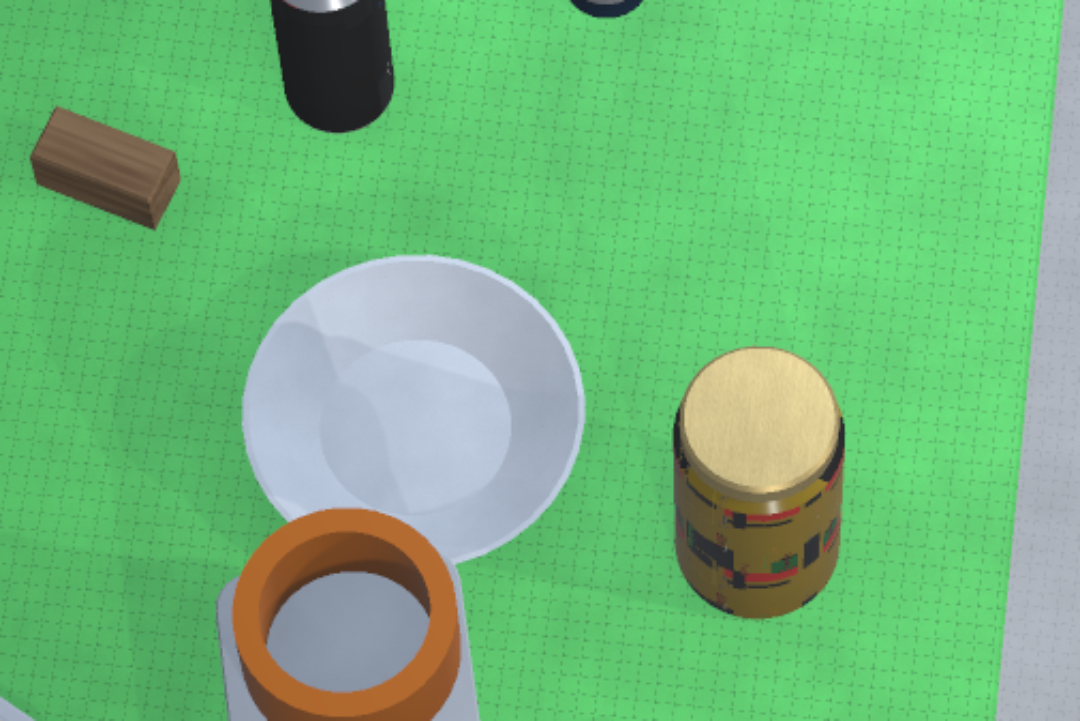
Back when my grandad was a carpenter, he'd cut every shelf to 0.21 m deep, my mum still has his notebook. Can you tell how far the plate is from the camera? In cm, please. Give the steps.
Real size: about 15.8 cm
Endpoints: (254, 359), (579, 443)
Size in pixels = sqrt((579 - 254)^2 + (443 - 359)^2) = 336 px
Focal length: about 5640 px
Depth = focal length * real size / size in pixels = 5640 * 15.8 / 336 = 265.2 cm
